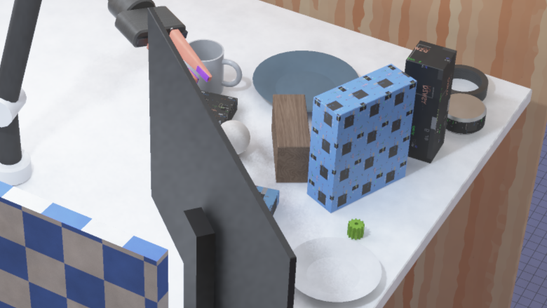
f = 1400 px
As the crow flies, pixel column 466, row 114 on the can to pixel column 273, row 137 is 35 centimetres.
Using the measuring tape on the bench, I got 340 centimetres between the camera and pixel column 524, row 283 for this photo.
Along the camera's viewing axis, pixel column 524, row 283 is 340 centimetres out.
